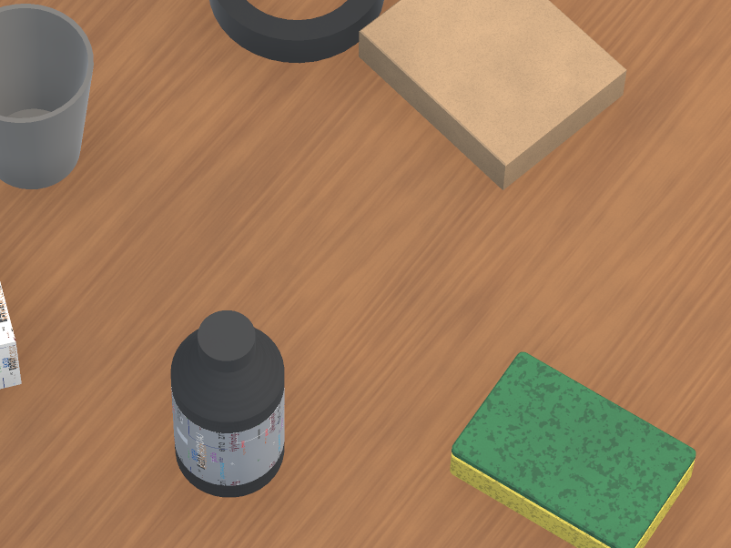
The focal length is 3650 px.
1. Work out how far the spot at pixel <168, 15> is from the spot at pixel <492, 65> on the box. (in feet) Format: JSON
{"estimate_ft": 0.6}
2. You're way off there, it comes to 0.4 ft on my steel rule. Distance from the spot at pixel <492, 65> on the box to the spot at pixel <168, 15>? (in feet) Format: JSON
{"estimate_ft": 0.4}
